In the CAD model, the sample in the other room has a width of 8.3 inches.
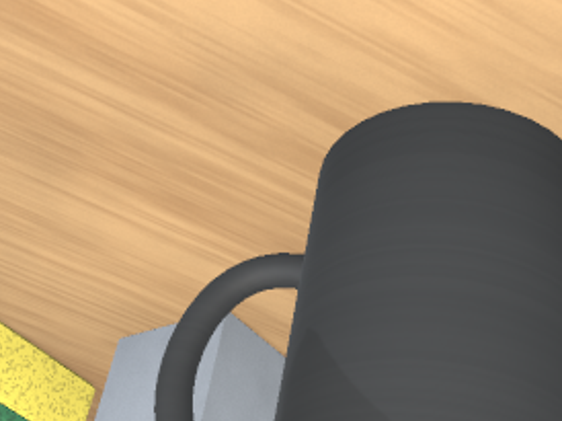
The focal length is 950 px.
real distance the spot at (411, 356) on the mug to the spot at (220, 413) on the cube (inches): 5.2
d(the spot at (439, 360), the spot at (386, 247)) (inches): 1.3
